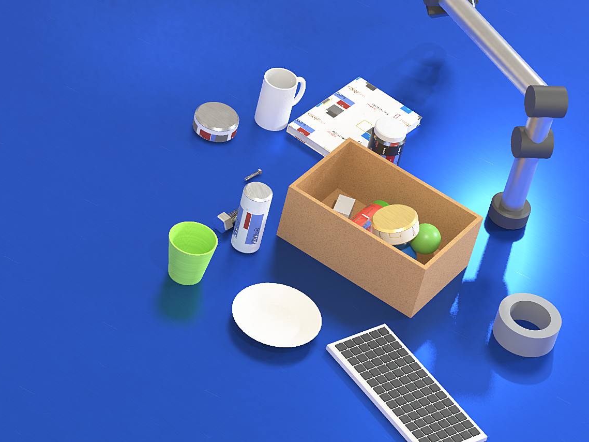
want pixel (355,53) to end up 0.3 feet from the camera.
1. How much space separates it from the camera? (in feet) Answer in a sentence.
The camera is 17.5 feet from pixel (355,53).
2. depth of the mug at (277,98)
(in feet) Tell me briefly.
16.6 feet or so.
